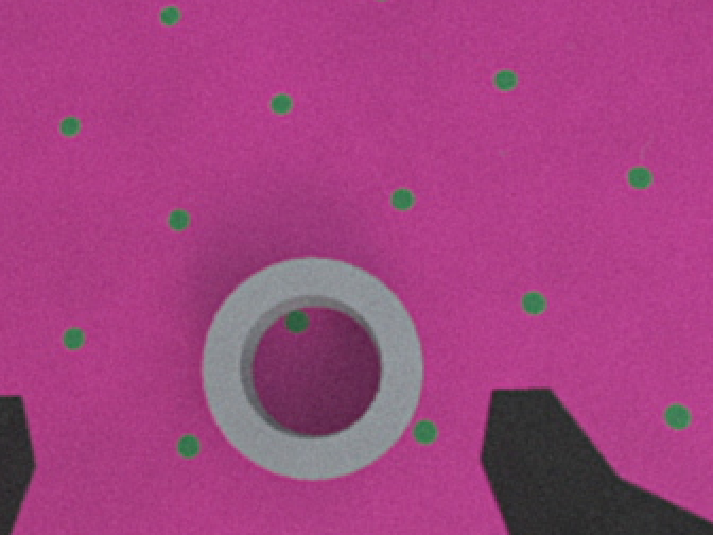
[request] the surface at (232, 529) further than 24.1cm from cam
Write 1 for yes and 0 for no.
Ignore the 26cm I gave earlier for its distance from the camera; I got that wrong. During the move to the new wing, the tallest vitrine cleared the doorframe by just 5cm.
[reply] 0
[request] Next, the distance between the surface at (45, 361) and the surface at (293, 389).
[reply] 6.5cm
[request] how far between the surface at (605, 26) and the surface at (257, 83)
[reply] 9.1cm
